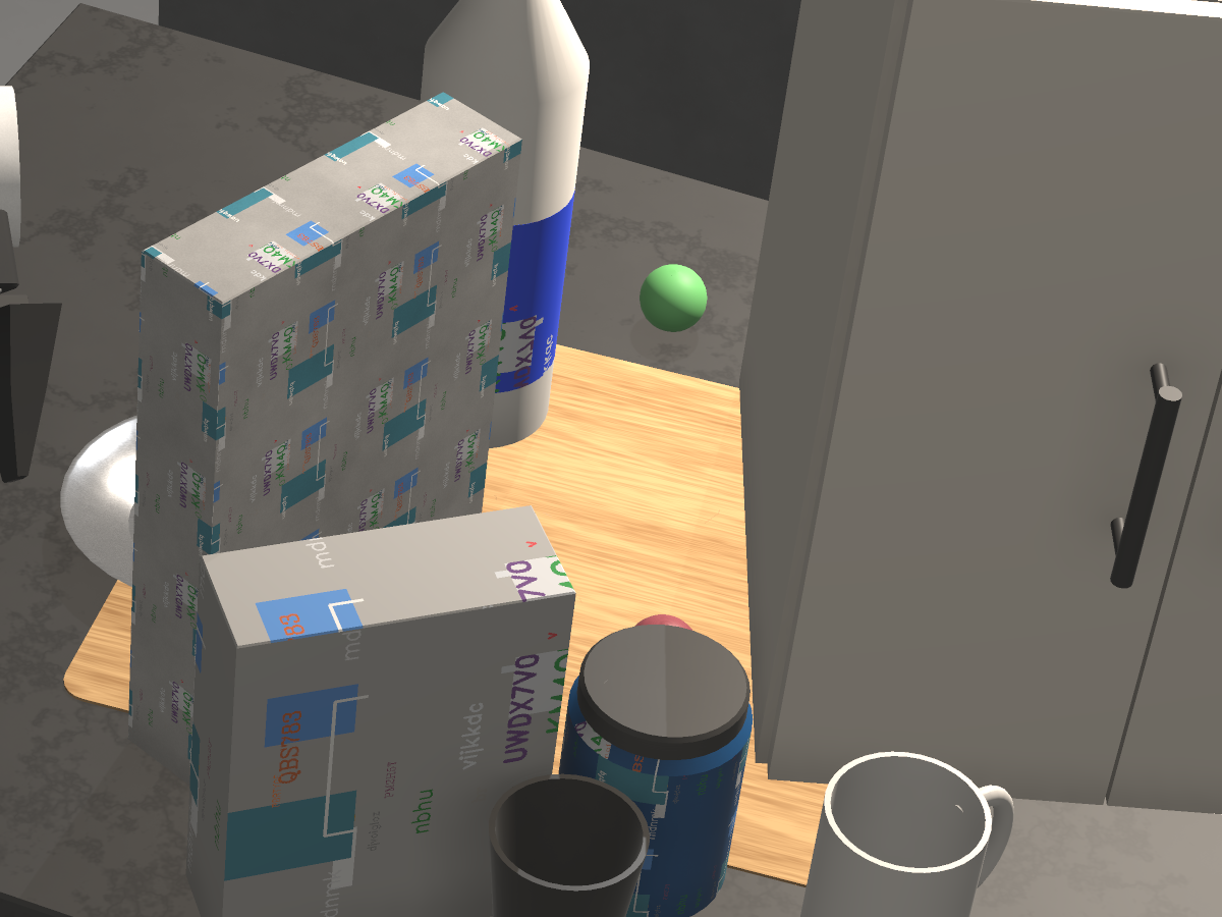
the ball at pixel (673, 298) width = 0.04 m.
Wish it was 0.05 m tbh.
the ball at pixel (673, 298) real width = 0.04 m.
